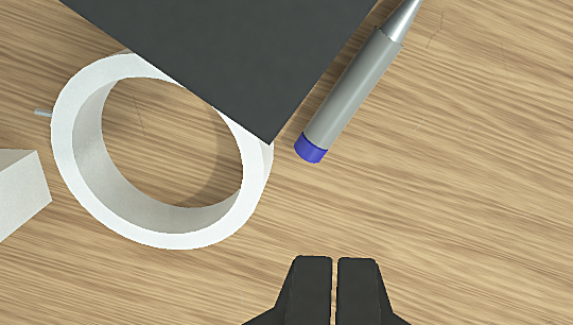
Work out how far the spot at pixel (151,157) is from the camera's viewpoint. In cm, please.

22.6 centimeters.

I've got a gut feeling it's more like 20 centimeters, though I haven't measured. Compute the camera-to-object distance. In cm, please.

22.6 centimeters.

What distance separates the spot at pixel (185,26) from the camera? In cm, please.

11.7 centimeters.

